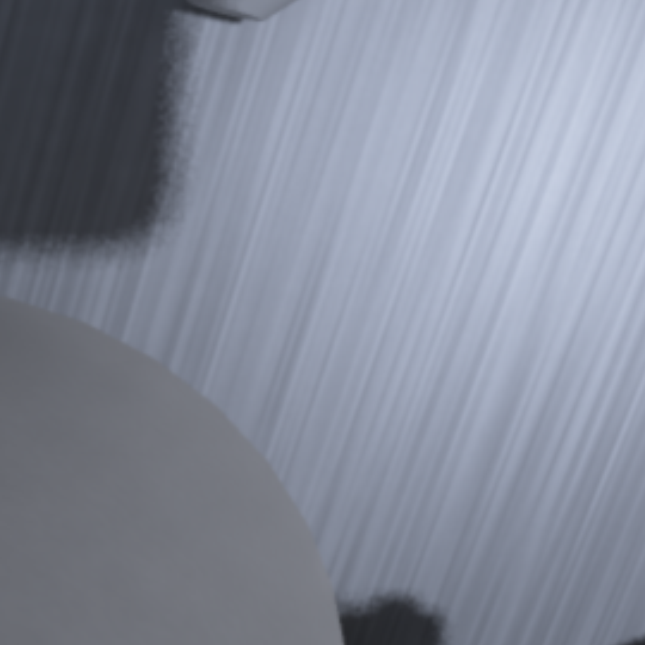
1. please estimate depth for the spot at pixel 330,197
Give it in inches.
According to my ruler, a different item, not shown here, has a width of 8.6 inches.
3.6 inches
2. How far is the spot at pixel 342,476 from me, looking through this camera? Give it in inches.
3.9 inches
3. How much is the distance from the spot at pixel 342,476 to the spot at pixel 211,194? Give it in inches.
1.2 inches
